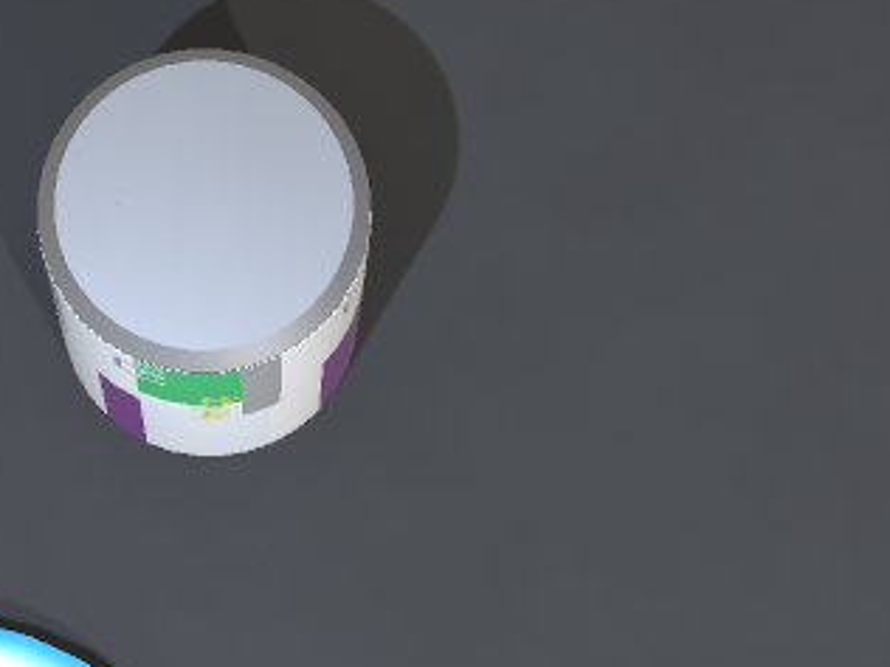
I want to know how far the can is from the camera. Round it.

75 cm

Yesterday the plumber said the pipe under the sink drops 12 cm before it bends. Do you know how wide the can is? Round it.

7 cm

